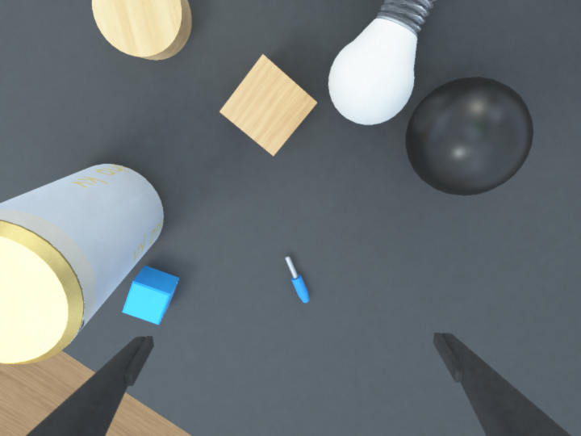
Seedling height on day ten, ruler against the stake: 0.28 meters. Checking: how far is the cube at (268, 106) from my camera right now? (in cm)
21.2 cm.
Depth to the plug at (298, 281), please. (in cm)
28 cm.
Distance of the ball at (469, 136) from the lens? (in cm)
19.4 cm.
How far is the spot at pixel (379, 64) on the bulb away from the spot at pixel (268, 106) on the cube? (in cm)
6.2 cm.
